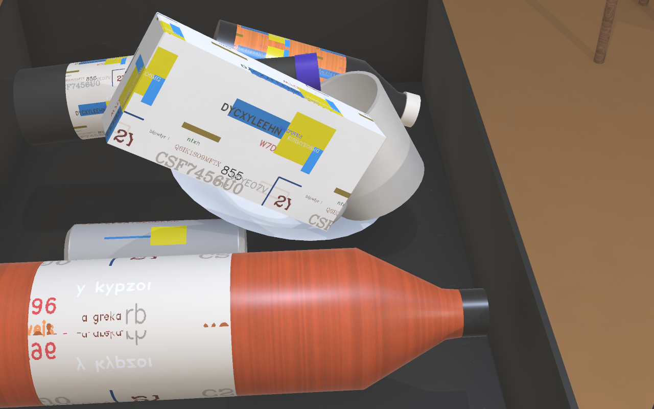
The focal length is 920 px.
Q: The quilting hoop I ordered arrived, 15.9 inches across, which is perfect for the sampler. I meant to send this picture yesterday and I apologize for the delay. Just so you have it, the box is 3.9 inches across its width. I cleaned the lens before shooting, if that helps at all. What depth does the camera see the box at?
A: roughly 26.7 inches
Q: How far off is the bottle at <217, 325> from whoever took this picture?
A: roughly 23.8 inches
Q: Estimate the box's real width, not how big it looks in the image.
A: 3.9 inches
